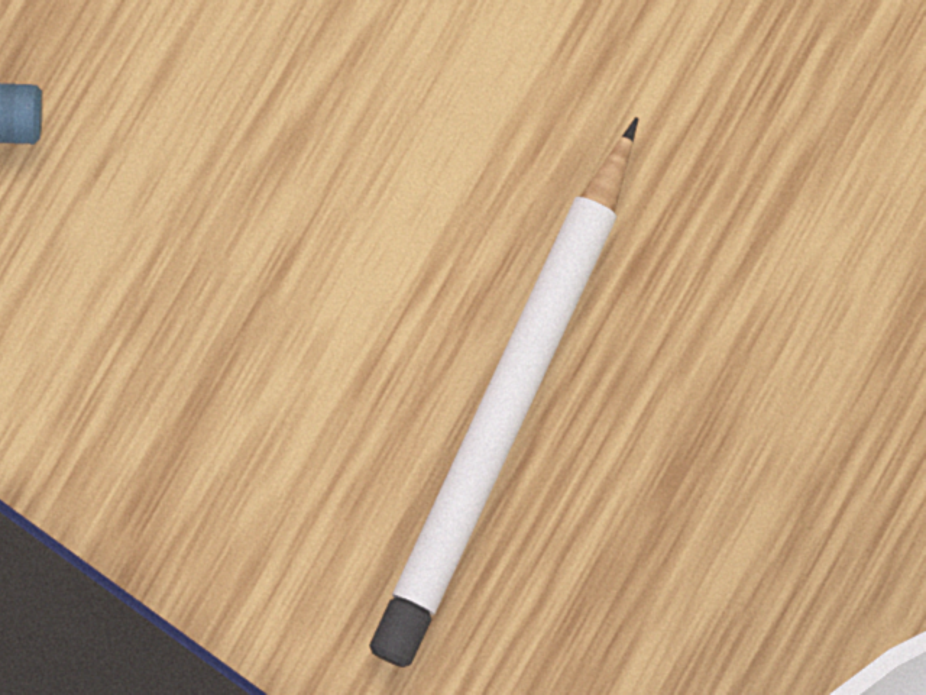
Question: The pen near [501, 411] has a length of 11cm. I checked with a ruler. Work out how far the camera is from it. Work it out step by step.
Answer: True size ≈ 11.0 cm, as given
Edge pixels: (387, 660), (637, 117)
Size in pixels = √((637 - 387)² + (660 - 117)²) = 598 px
Focal length ≈ 4990 px
Depth = focal length · true size / size in pixels = 4990 · 11.0 / 598 = 91.8 cm
